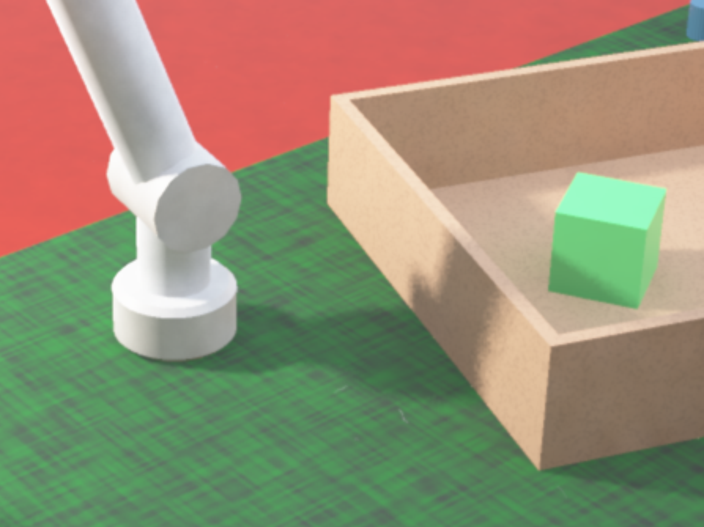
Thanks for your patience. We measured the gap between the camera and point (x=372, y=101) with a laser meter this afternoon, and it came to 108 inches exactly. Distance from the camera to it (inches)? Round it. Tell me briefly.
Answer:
The depth is 108 inches.
